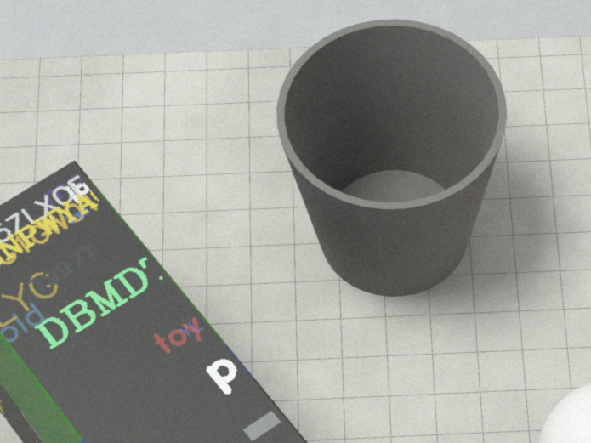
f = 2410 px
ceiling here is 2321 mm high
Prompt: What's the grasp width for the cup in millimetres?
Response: 83 mm

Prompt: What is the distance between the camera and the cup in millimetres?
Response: 979 mm

